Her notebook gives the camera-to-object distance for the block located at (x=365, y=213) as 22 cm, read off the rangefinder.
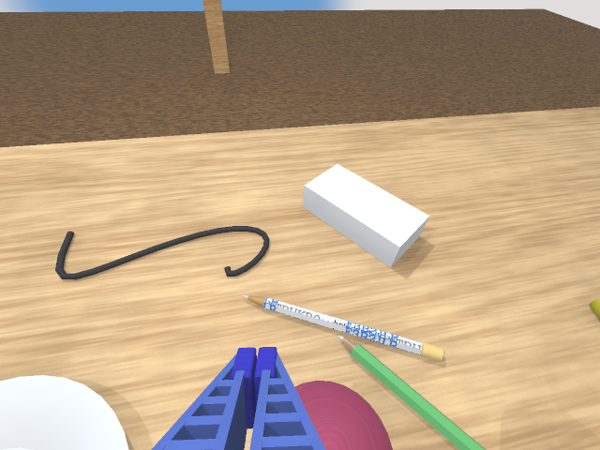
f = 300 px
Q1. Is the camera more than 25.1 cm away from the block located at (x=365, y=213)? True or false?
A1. False.

